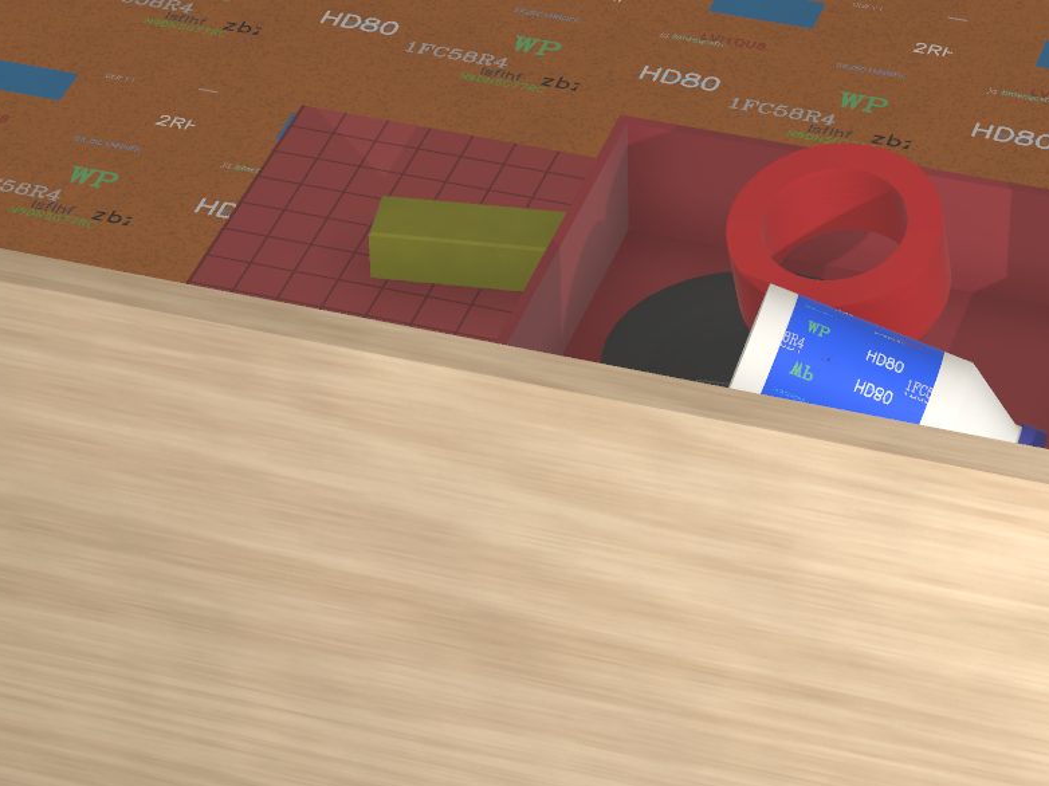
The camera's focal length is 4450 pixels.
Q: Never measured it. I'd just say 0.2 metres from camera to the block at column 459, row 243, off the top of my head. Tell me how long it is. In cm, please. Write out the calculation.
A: Distance from the camera ≈ 240.9 cm
Edges: (369, 236), (544, 252)
Size in pixels = √((544 - 369)² + (252 - 236)²) = 176 px
Real size = distance from the camera × size in pixels / focal length = 240.9 × 176 / 4450 = 9.5 cm
